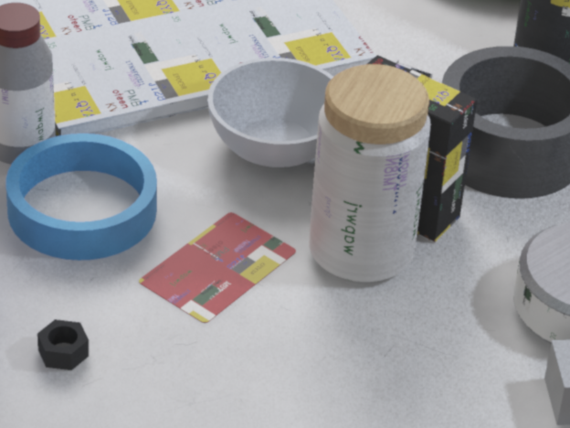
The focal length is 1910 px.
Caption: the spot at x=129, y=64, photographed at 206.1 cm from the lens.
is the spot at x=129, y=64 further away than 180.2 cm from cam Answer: Yes.
